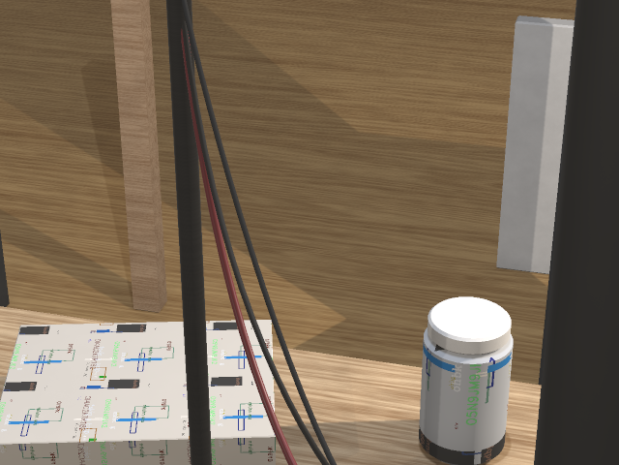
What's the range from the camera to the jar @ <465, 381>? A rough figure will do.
approximately 40 inches
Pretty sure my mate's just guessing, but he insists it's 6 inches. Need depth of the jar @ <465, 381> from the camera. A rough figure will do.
approximately 40 inches
